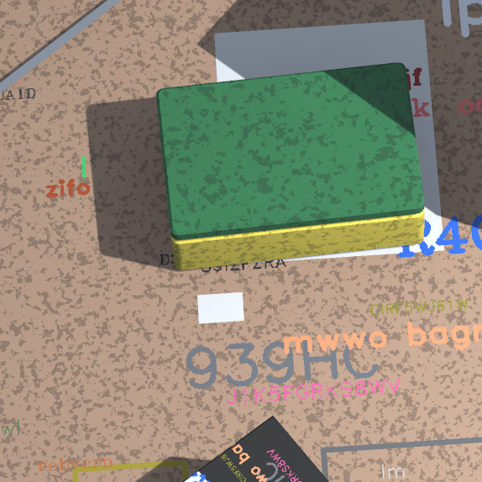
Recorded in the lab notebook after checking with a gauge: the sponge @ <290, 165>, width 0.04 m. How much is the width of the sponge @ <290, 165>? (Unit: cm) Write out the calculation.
Physical size = 4.0 cm (as stated)
Answer: 4.0 cm
